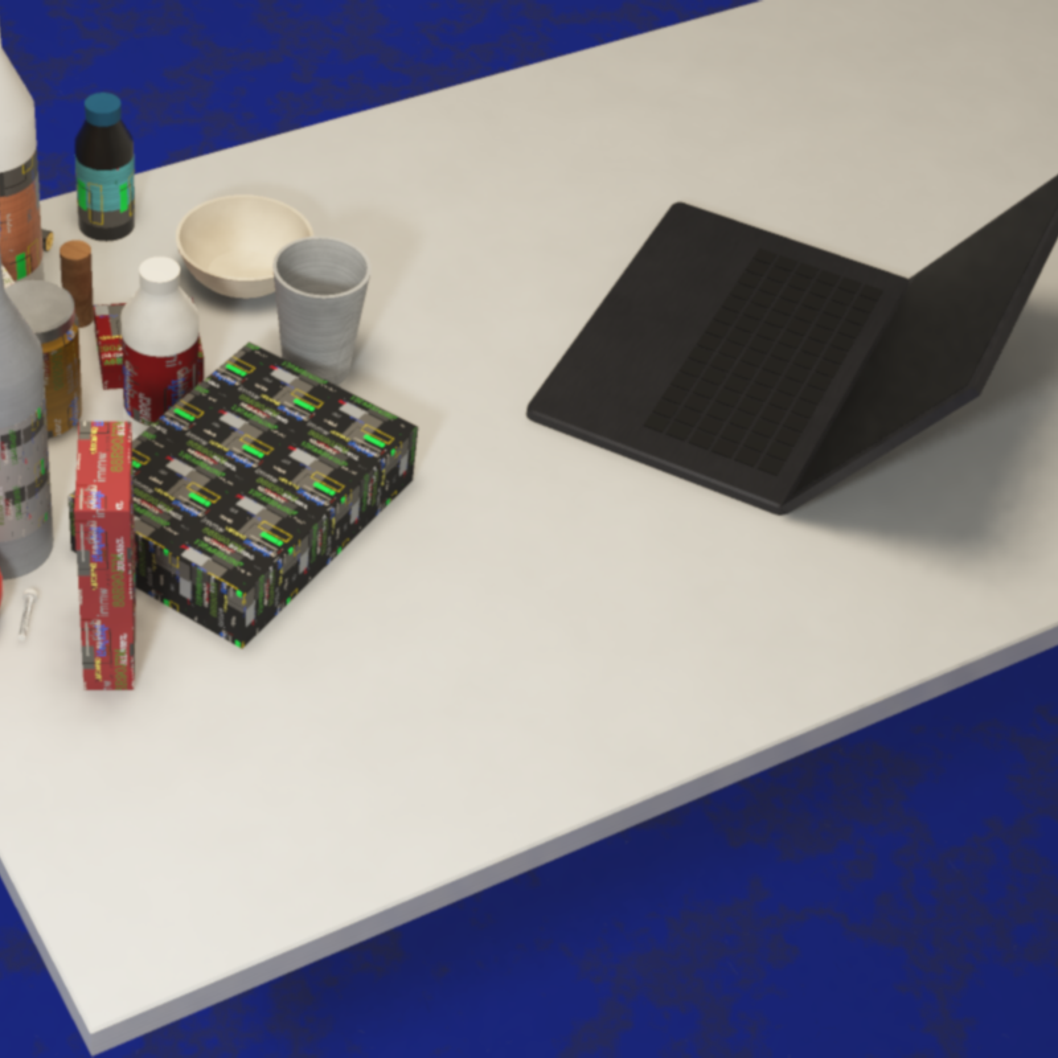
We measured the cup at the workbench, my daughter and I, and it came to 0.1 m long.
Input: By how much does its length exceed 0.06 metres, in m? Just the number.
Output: 0.04
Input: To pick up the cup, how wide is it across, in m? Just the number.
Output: 0.06
